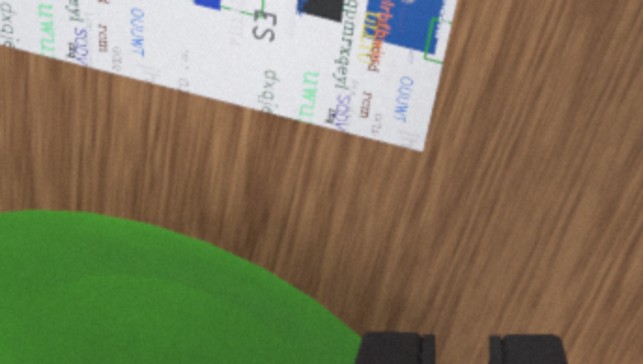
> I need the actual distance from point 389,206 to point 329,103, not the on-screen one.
Roughly 0.039 m.
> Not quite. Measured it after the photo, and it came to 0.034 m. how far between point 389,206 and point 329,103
I get 0.034 m.
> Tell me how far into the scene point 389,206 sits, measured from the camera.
0.249 m from the camera.
